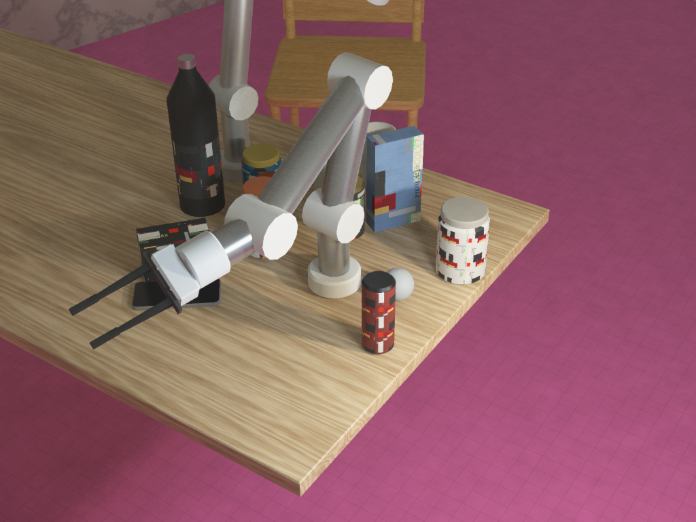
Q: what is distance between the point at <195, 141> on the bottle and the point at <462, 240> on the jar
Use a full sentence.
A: The Euclidean distance from the point at <195, 141> on the bottle to the point at <462, 240> on the jar measures 0.52 metres.
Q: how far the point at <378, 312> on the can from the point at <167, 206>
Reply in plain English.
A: Straight-line distance, the point at <378, 312> on the can to the point at <167, 206>: 0.6 metres.
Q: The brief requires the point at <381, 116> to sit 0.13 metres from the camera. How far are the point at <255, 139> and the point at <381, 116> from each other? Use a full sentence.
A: The Euclidean distance from the point at <255, 139> to the point at <381, 116> measures 1.5 metres.
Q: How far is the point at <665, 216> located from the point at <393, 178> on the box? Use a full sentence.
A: The vector from the point at <393, 178> on the box to the point at <665, 216> has a length of 1.54 metres.
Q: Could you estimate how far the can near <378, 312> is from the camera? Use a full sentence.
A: Seen from the camera, the can near <378, 312> lies at a depth of 1.57 metres.
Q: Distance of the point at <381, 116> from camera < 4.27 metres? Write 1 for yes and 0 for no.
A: 1
